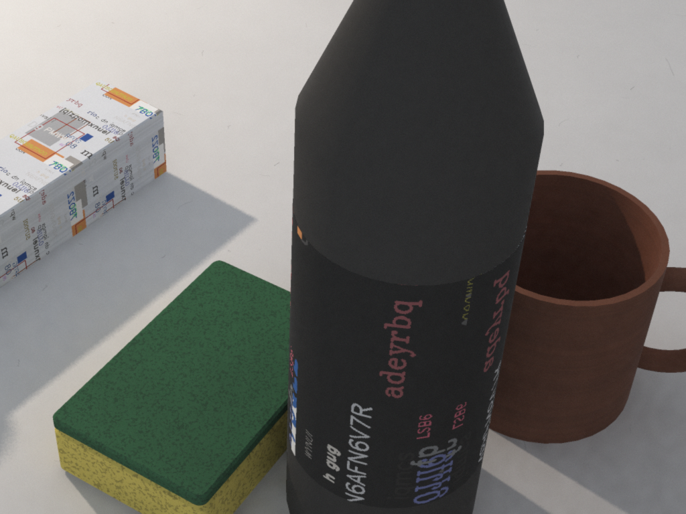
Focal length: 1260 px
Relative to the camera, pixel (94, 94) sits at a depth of 63.5 cm.
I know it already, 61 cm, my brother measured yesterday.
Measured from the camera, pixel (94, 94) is 61 cm away.
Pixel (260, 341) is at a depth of 50.1 cm.
